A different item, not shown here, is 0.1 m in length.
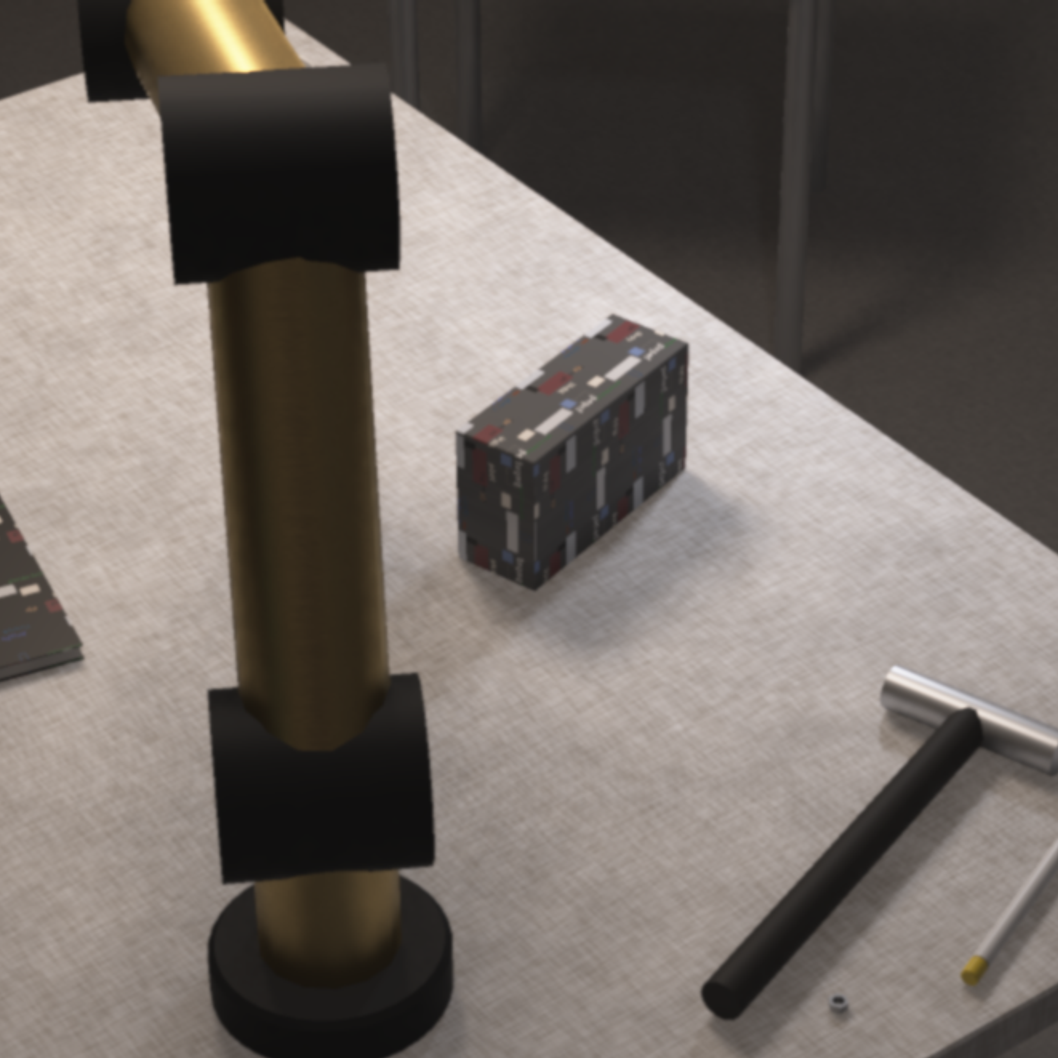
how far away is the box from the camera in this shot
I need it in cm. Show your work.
Physical span ~ 18.6 cm
Opposite edges: (458, 541), (687, 353)
Span in the image = sqrt((687 - 458)**2 + (541 - 353)**2) = 296 px
Focal length ~ 3340 px
Distance from the camera = focal length * physical span / span in the image = 3340 * 18.6 / 296 = 209.9 cm
